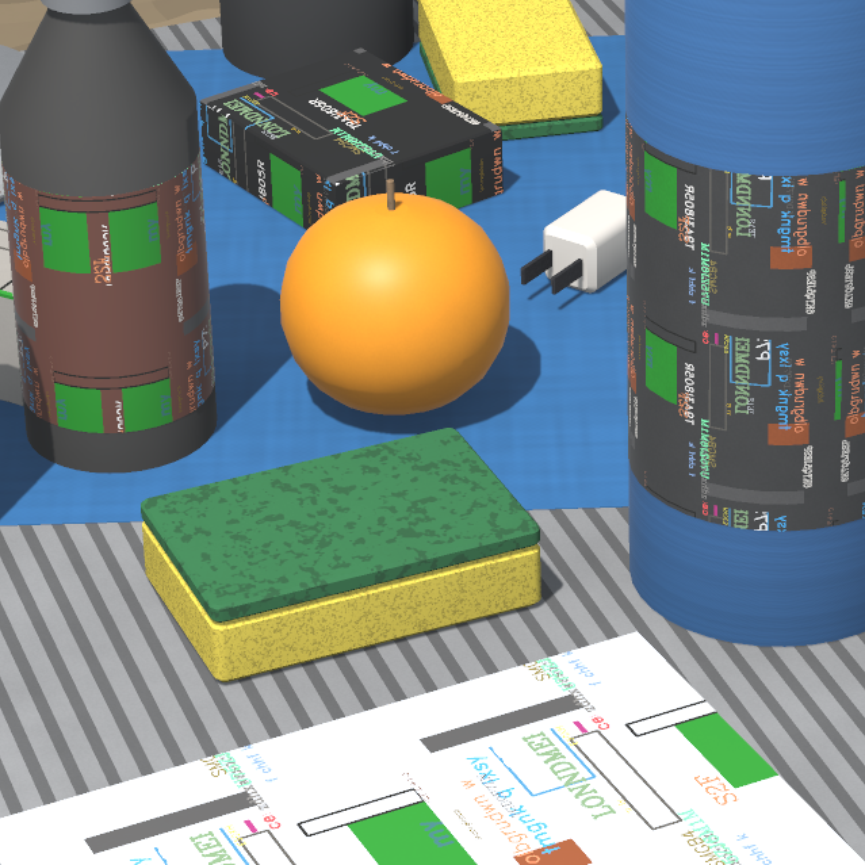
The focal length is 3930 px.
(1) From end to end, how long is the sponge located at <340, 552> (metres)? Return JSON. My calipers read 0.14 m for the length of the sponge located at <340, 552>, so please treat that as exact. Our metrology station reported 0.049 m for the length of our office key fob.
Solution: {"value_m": 0.14}
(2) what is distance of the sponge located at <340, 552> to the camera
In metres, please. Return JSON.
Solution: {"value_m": 1.44}
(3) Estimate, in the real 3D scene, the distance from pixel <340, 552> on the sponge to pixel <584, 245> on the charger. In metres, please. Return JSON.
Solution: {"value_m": 0.28}
